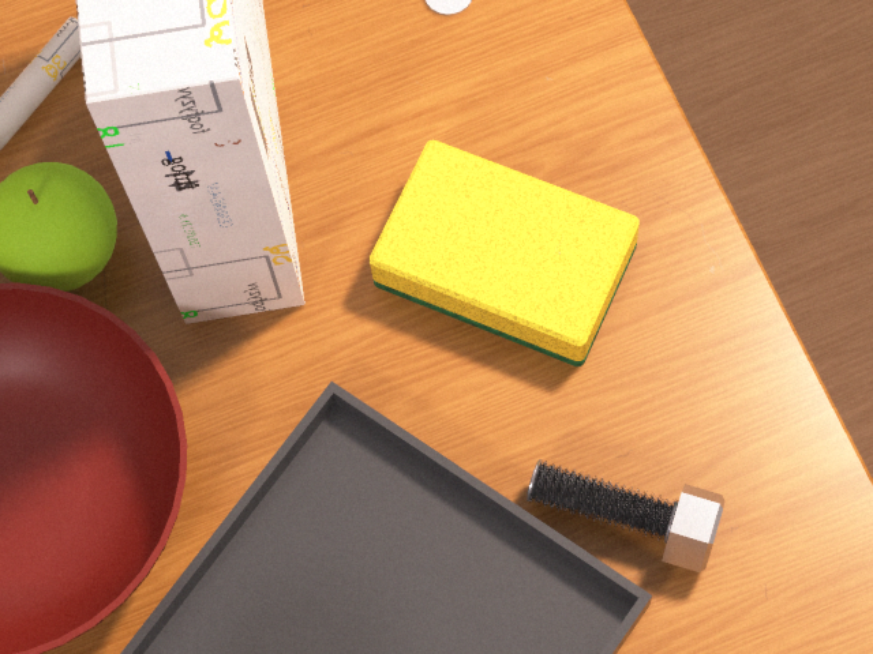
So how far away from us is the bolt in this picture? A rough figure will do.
0.82 m
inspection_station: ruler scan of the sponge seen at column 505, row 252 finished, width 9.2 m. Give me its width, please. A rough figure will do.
9.2 m can't be right. It looks like about 0.07 m.
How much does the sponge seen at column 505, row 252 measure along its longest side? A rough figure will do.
0.11 m
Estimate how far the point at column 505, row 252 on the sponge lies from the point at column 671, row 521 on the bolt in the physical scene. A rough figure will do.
0.14 m
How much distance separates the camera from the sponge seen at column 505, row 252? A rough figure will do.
0.86 m
